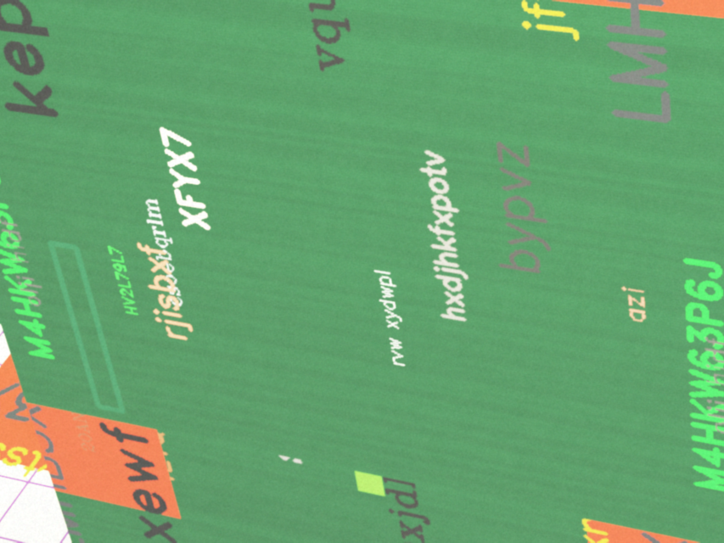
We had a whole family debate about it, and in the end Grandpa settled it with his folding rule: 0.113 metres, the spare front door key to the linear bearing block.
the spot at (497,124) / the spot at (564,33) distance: 0.029 metres.
